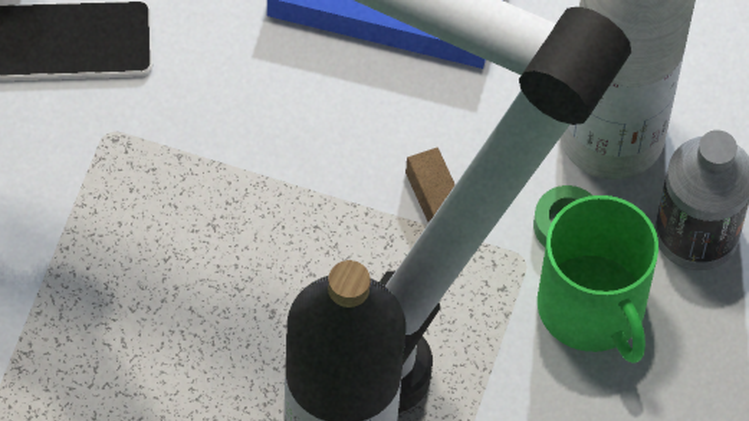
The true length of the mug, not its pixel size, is 0.13 meters.
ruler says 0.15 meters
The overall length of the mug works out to 0.15 meters.
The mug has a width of 0.1 meters.
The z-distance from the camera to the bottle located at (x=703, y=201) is 3.39 meters.
